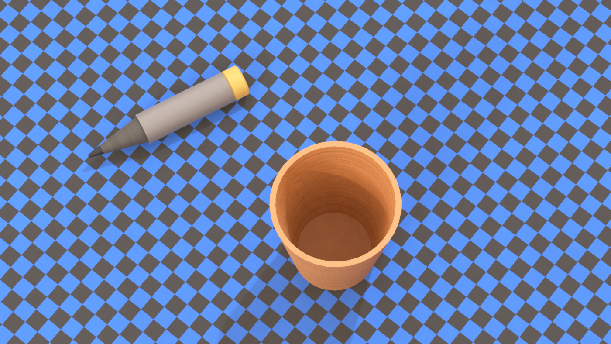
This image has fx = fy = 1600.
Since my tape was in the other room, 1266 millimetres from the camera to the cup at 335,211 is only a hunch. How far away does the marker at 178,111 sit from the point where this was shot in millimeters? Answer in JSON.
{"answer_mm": 921}

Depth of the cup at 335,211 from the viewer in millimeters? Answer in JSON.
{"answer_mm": 915}

